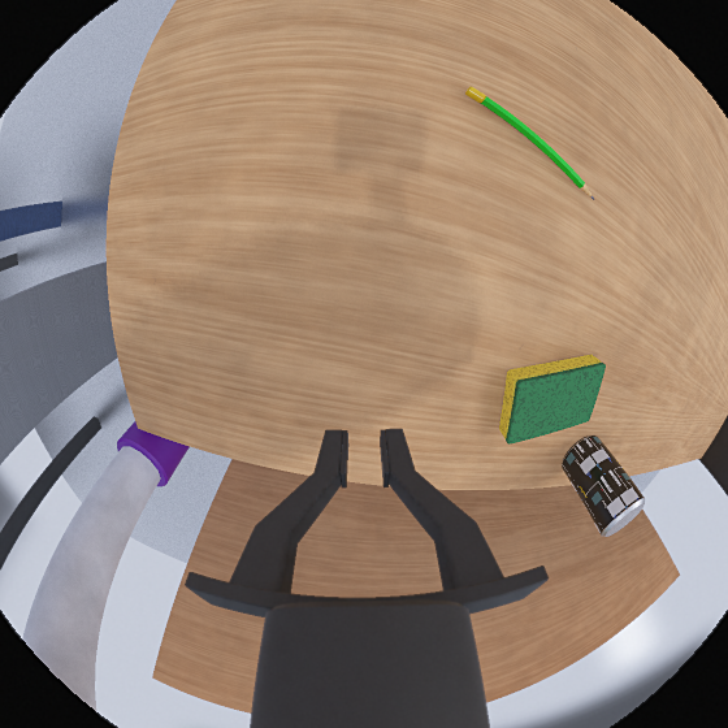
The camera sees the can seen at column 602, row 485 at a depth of 19.9 cm.
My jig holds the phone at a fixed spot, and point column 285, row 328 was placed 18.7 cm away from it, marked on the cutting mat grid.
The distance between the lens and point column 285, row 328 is 18.7 cm.
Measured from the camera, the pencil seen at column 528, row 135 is 11.5 cm away.
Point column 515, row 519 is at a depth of 59.7 cm.
